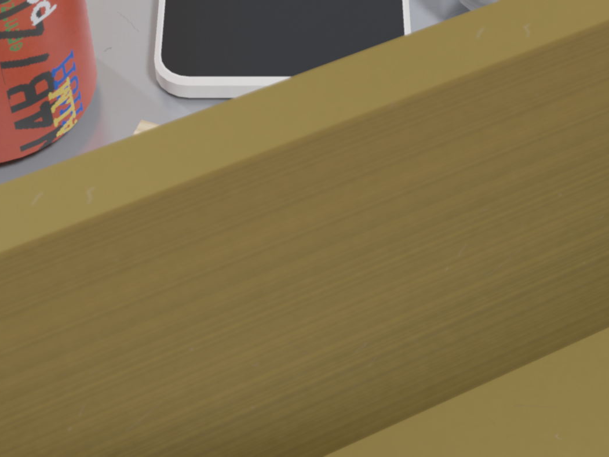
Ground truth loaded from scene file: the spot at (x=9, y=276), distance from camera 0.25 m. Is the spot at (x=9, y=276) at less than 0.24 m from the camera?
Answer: No.
